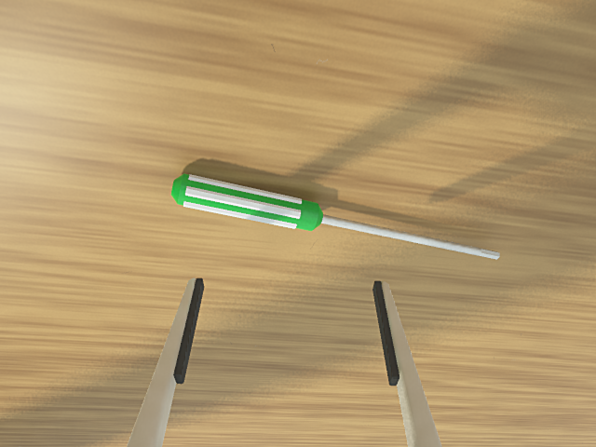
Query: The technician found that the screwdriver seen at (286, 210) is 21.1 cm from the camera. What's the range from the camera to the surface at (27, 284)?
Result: around 26.3 cm
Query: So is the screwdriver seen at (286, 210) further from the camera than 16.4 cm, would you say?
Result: yes
